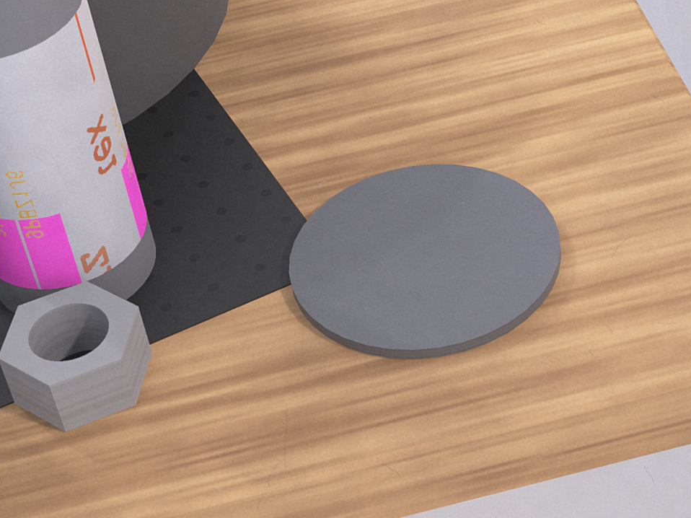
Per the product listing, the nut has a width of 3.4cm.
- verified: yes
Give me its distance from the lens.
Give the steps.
Actual size = 3.4 cm, as given
Edge pixels: (7, 381), (145, 331)
Size in the image = √((145 − 7)² + (381 − 331)²) = 147 px
Focal length ≈ 1880 px
Distance from the camera = focal length × actual size ÷ size in the image = 1880 × 3.4 ÷ 147 = 43.5 cm
